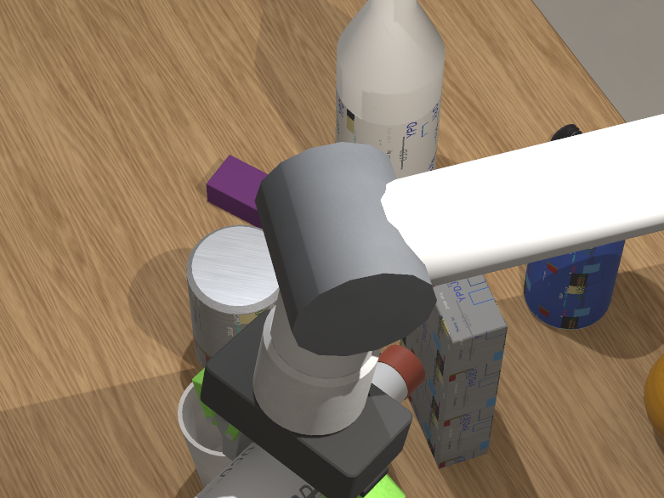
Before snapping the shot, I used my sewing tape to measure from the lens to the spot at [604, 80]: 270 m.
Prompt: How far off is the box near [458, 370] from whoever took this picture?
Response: 127.3 cm

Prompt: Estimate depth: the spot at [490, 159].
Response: 93.7 cm

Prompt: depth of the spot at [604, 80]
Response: It looks closer to 273.4 cm, so I'd double-check that 270 m.

